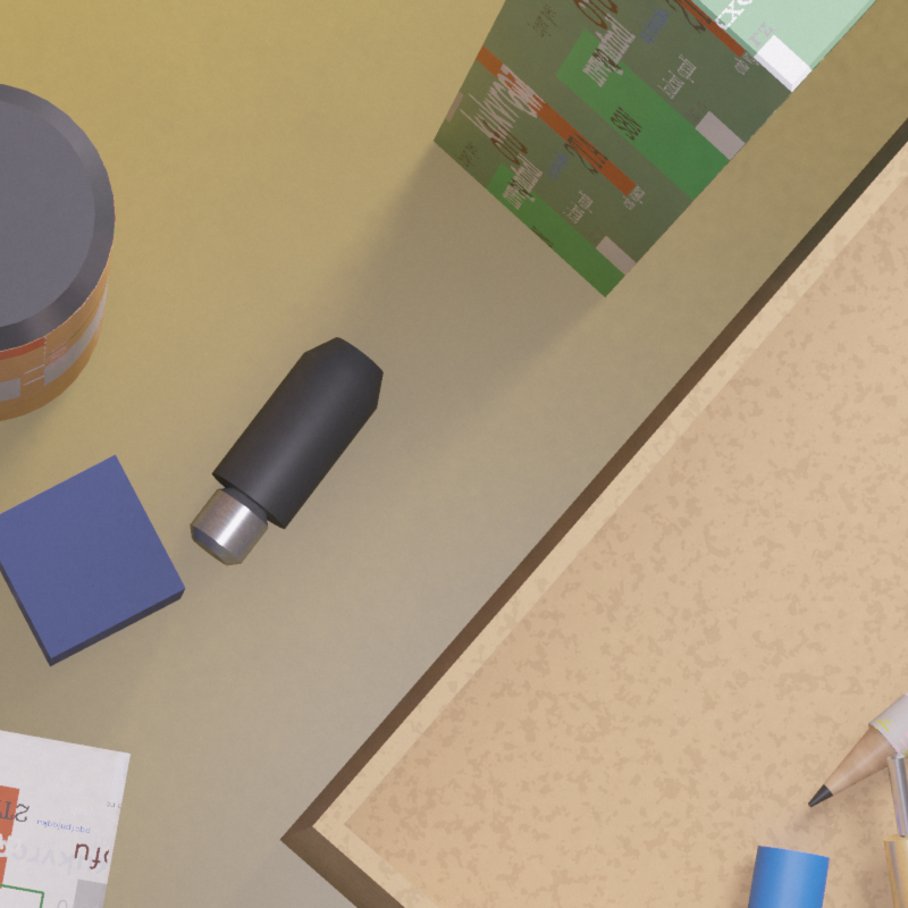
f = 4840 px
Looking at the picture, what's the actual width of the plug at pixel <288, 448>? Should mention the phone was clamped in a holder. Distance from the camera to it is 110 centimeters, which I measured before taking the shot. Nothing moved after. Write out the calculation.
Distance ≈ 110.0 cm (as stated)
Edge pixels: (248, 424), (321, 480)
Apparent span = √((321 − 248)² + (480 − 424)²) = 92 px
True span = distance × apparent span / focal length = 110.0 × 92 / 4840 = 2.1 cm
